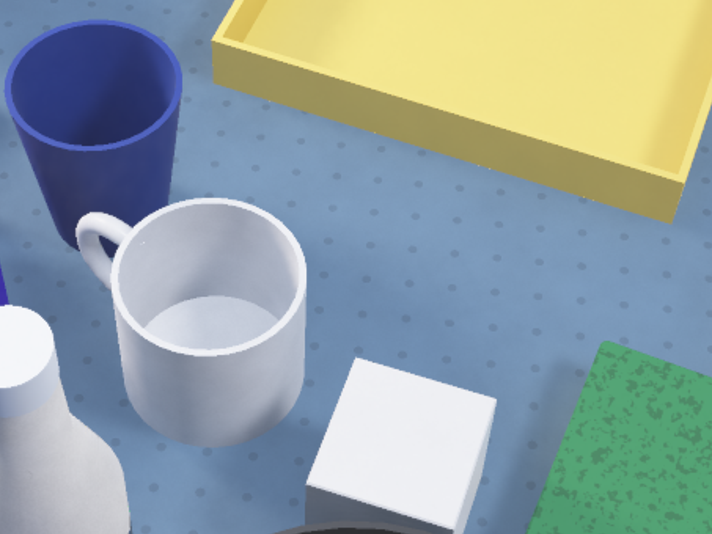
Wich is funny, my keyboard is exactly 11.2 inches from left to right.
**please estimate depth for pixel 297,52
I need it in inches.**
35.2 inches

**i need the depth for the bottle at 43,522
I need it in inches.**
21.8 inches

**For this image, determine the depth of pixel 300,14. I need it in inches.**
35.9 inches

